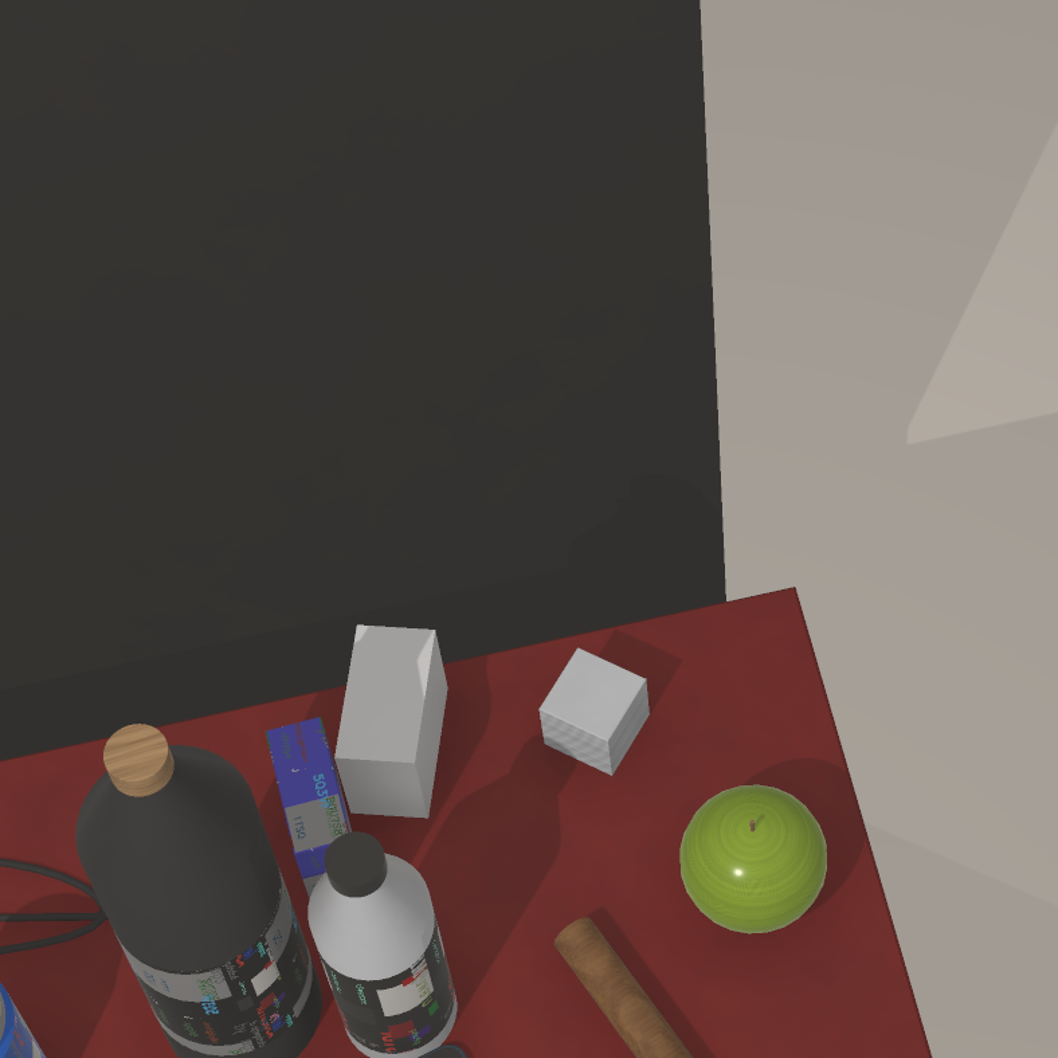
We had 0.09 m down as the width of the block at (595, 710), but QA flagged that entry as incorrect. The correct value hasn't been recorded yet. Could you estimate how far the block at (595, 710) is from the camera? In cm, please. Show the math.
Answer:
Real size ≈ 5.6 cm
Endpoints: (551, 690), (638, 731)
Apparent size = √((638 - 551)² + (731 - 690)²) = 96 px
Focal length ≈ 3000 px
Distance = focal length × real size / apparent size = 3000 × 5.6 / 96 = 175.0 cm
